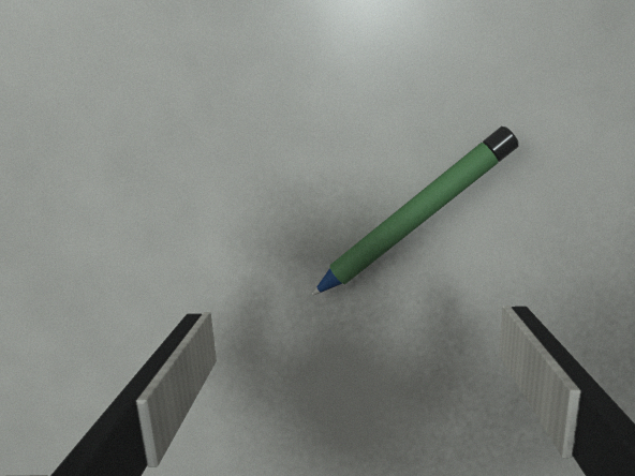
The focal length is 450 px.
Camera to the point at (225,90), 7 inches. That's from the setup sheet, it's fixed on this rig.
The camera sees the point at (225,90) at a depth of 7 inches.
